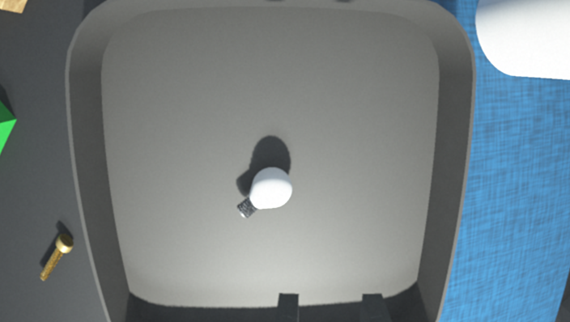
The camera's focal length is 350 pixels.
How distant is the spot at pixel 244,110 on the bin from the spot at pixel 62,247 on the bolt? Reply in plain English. The vector from the spot at pixel 62,247 on the bolt to the spot at pixel 244,110 on the bin has a length of 19 centimetres.
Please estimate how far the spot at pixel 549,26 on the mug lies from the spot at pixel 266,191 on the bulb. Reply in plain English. Taking depth into account, the spot at pixel 549,26 on the mug and the spot at pixel 266,191 on the bulb are 20.9 centimetres apart.
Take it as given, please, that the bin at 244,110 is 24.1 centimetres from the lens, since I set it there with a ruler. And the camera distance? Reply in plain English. The bin at 244,110 sits 24.1 centimetres from the camera.
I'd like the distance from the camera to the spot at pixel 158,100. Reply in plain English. The spot at pixel 158,100 sits 23.6 centimetres from the camera.
